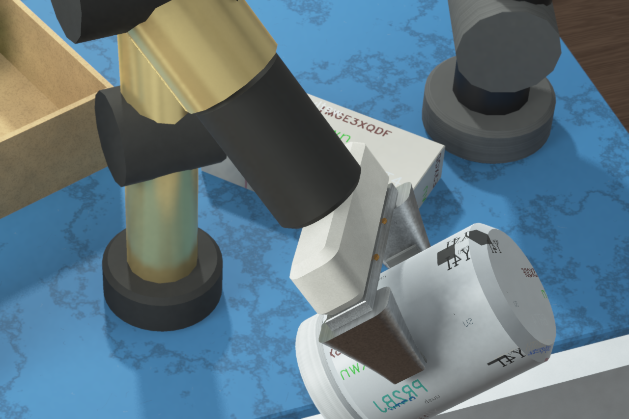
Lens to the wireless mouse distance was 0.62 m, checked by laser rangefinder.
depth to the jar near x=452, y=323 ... 0.84 m
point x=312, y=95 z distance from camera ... 1.52 m
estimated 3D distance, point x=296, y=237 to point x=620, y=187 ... 0.26 m
